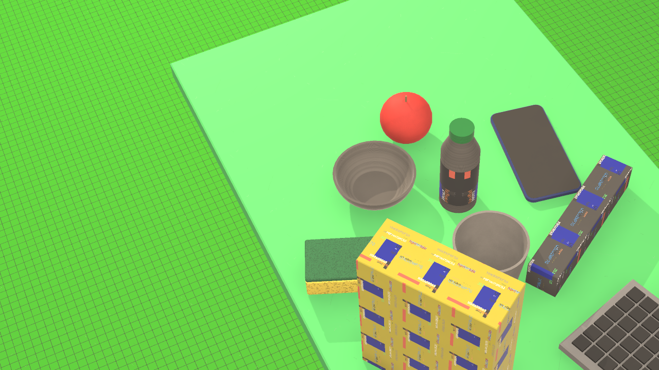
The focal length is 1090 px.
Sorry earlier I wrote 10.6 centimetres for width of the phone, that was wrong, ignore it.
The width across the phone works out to 7.7 centimetres.
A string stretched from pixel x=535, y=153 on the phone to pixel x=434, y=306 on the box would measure 41.9 centimetres.
